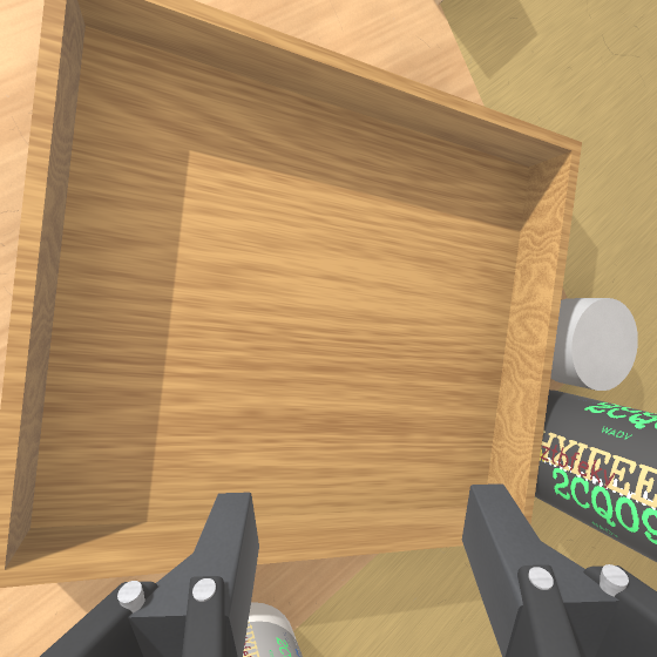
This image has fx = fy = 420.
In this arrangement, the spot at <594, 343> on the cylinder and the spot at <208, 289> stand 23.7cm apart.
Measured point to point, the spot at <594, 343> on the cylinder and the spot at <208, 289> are 23.7cm apart.
